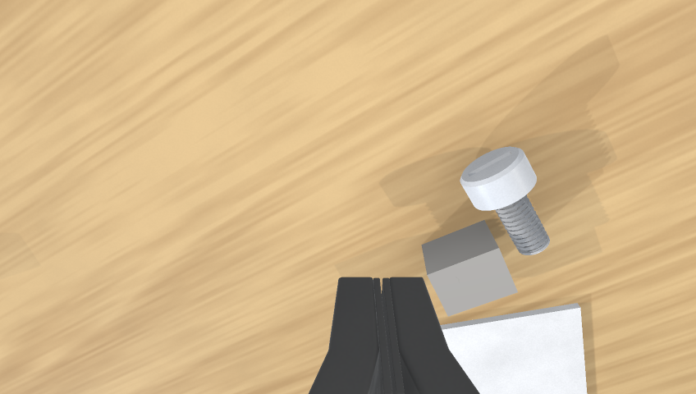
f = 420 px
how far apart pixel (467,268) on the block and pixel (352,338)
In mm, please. 117 mm
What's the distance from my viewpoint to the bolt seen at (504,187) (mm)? 179 mm
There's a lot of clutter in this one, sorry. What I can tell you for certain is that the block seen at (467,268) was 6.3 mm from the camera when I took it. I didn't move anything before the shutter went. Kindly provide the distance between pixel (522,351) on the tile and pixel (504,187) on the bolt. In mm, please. 119 mm
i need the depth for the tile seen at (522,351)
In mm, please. 244 mm
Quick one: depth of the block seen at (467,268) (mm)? I think there's been a mix-up: it looks like 196 mm, not 6.3 mm.
